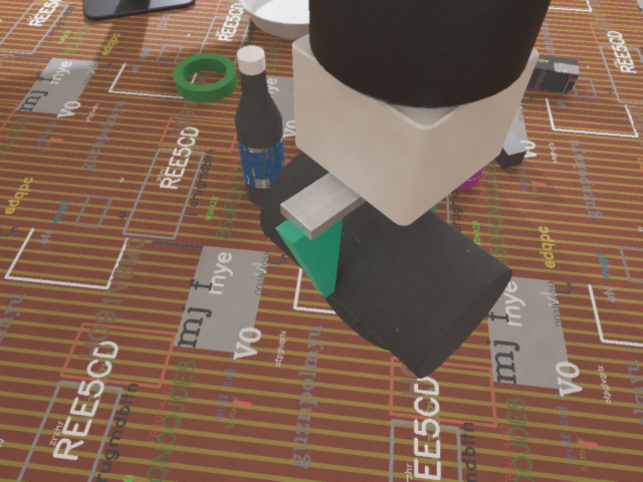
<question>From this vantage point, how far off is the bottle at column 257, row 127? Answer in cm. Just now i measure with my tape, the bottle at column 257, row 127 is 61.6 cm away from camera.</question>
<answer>61.6 cm</answer>
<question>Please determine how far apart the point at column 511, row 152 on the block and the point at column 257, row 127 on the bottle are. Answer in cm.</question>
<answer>approximately 40.1 cm</answer>
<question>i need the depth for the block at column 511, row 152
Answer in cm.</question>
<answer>approximately 76.6 cm</answer>
